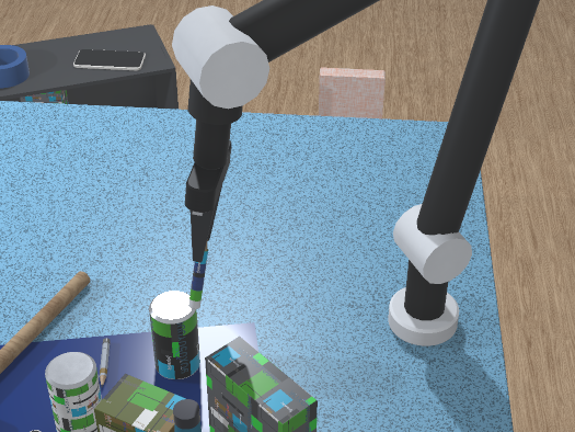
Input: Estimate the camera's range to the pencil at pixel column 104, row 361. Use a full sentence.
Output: The range from the camera to the pencil at pixel column 104, row 361 is 153 centimetres.
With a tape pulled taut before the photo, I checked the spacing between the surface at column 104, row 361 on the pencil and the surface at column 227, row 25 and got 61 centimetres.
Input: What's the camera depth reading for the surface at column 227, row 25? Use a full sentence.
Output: The camera sees the surface at column 227, row 25 at a depth of 113 centimetres.
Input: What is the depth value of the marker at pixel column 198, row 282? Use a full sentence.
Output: The marker at pixel column 198, row 282 sits 133.8 centimetres from the camera.
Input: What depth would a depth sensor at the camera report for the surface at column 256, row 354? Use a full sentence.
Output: Relative to the camera, the surface at column 256, row 354 sits at a depth of 126.6 centimetres.
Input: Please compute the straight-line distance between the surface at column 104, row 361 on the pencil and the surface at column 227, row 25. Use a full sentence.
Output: Measured point to point, the surface at column 104, row 361 on the pencil and the surface at column 227, row 25 are 61 centimetres apart.
